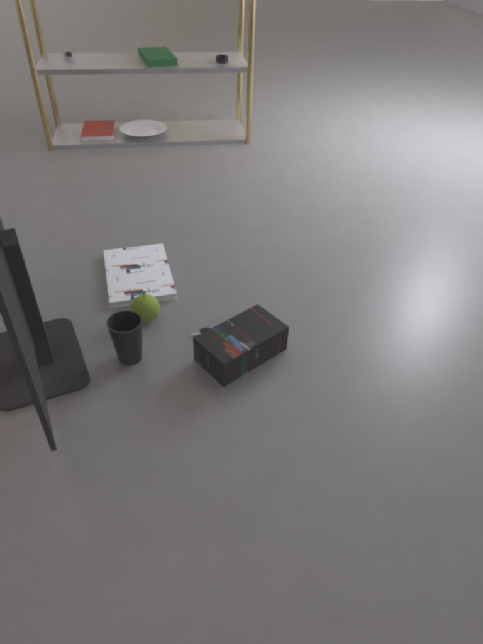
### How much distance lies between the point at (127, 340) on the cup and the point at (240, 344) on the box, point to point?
It's about 21.3 cm.

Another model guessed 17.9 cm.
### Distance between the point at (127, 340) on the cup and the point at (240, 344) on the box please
approx 21.3 cm

